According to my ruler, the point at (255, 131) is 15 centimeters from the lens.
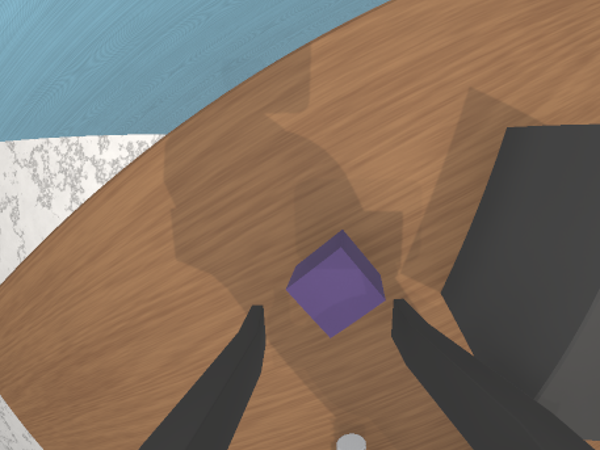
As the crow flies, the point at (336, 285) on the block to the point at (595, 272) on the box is 8.9 centimeters.
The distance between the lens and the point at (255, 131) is 15 centimeters.
